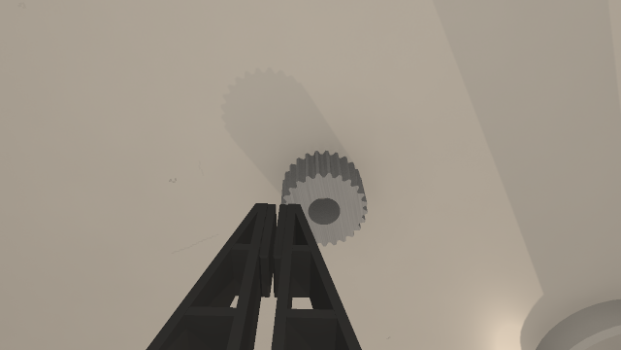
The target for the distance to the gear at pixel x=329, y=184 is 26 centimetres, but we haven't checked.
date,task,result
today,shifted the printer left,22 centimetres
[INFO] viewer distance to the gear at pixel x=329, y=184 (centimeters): 19
